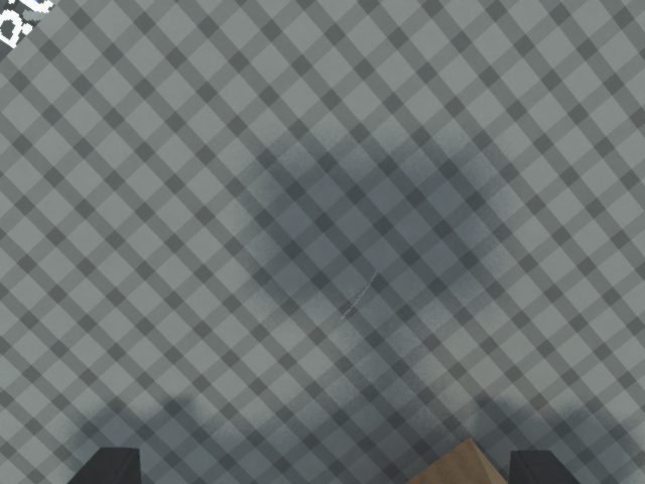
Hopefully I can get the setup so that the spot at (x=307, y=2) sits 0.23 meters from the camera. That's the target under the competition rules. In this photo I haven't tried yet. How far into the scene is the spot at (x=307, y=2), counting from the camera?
Approx. 0.119 meters
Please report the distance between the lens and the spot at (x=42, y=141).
Approx. 0.125 meters
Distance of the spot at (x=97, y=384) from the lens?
Approx. 0.135 meters
